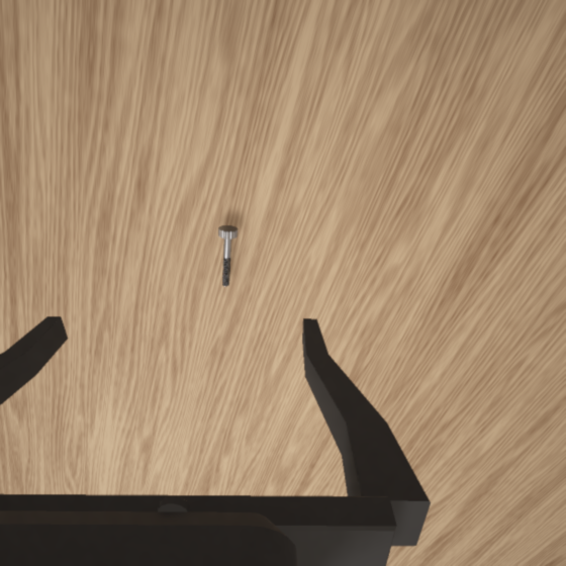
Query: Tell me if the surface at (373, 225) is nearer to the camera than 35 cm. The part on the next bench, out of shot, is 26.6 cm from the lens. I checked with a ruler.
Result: yes
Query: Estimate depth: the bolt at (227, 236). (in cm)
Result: roughly 21.7 cm
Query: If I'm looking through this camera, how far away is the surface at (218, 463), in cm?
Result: roughly 33.5 cm
